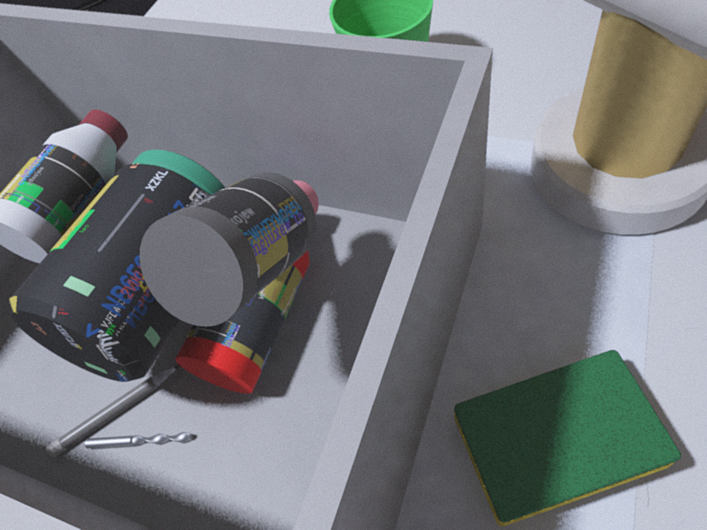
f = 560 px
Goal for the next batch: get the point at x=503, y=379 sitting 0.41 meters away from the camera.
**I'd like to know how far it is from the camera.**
0.39 meters

